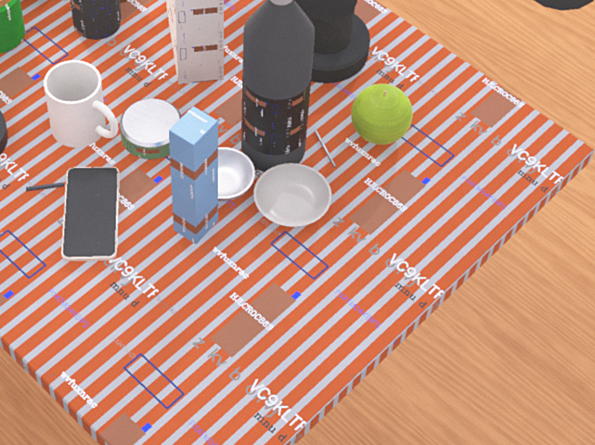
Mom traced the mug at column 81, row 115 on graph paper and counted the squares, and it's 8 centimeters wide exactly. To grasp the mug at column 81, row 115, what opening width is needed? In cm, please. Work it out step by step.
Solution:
Physical size: about 8.0 cm, as given
Answer: 8.0 cm
